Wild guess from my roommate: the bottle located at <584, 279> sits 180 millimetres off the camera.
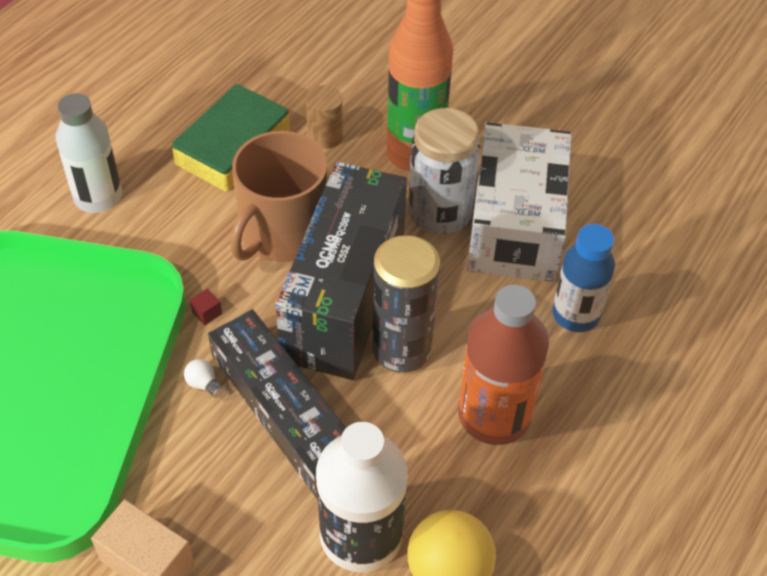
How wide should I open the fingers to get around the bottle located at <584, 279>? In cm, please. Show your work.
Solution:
Distance from the camera ≈ 99.0 cm
Edges: (560, 271), (609, 284)
Apparent size = sqrt((609 - 560)^2 + (284 - 271)^2) = 51 px
Focal length ≈ 1150 px
True size = distance from the camera * apparent size / focal length = 99.0 * 51 / 1150 = 4.4 cm
